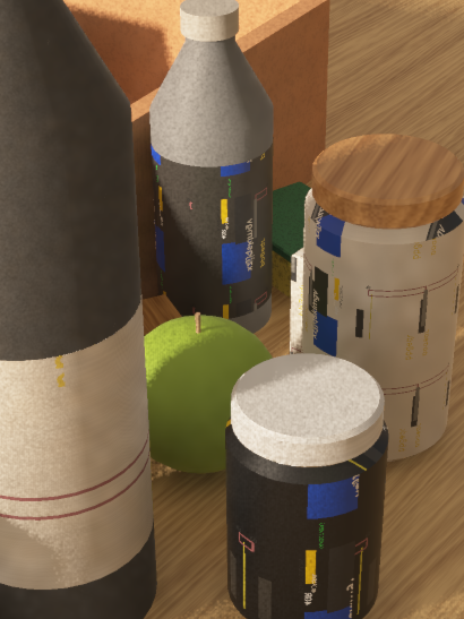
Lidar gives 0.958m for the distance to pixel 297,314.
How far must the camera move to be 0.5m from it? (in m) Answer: Going by the figure you gave, it's 0.458m.
